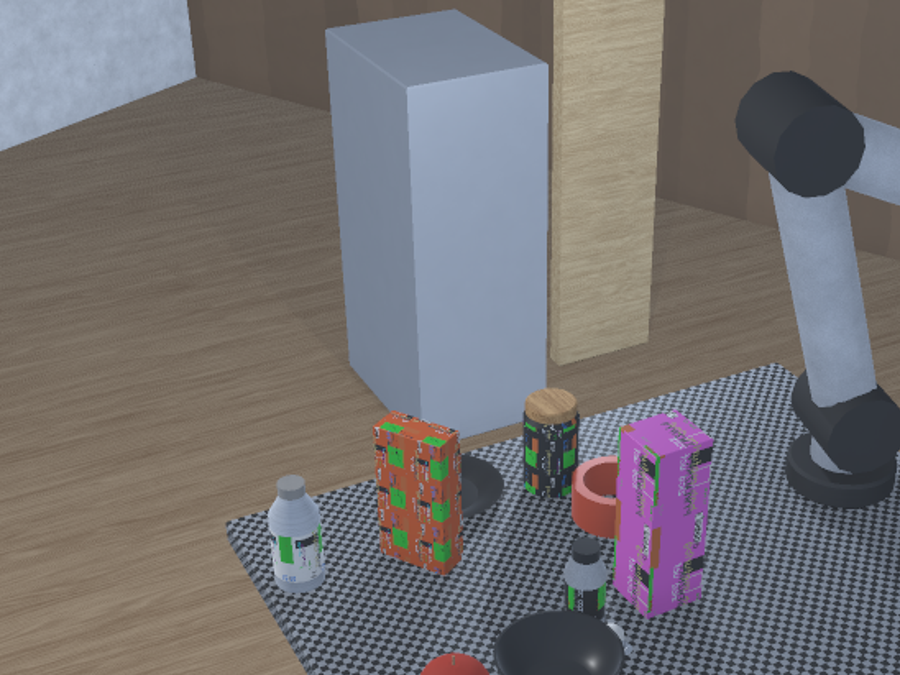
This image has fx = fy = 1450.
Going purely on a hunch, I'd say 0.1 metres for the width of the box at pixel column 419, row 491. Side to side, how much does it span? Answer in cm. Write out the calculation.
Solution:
Depth ≈ 161.2 cm
Opposite edges: (379, 495), (461, 491)
Apparent size = √((461 - 379)² + (495 - 491)²) = 82 px
Real size = depth × apparent size / focal length = 161.2 × 82 / 1450 = 9.1 cm
